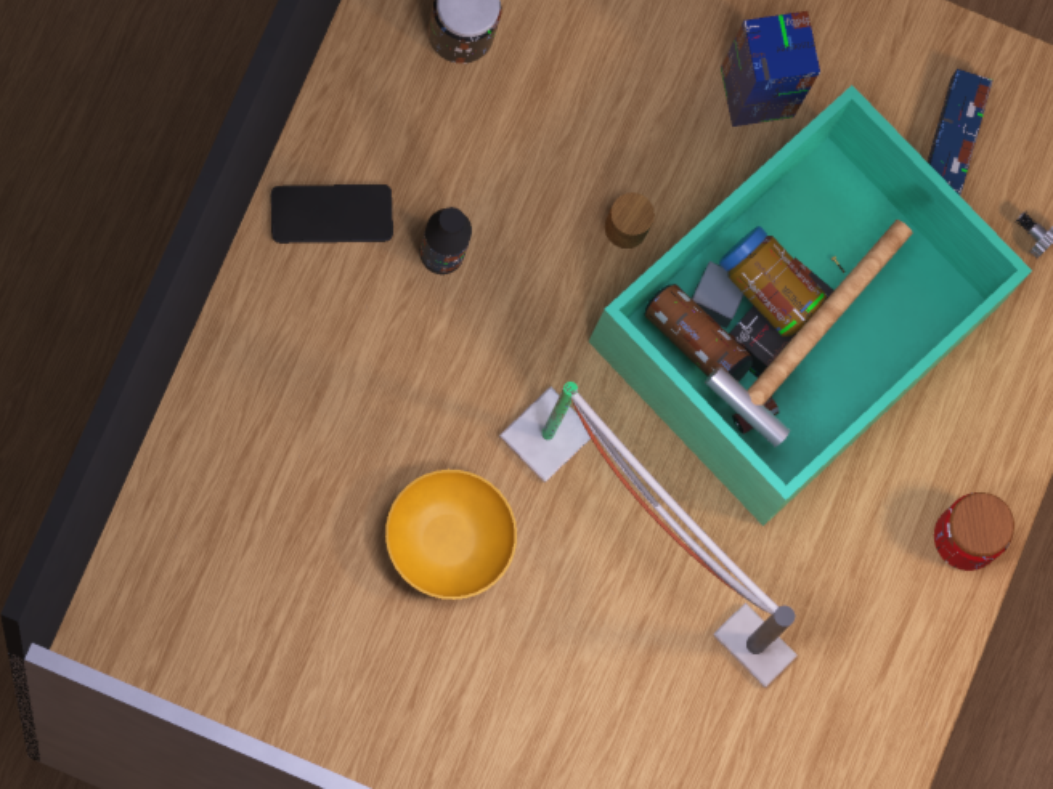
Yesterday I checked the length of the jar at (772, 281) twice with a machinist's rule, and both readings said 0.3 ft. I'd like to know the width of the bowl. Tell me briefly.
0.4 ft
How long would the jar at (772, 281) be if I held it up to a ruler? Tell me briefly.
0.3 ft.
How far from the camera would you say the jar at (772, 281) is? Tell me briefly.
11.8 ft.
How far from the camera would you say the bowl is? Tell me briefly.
The camera is 11.9 ft from the bowl.
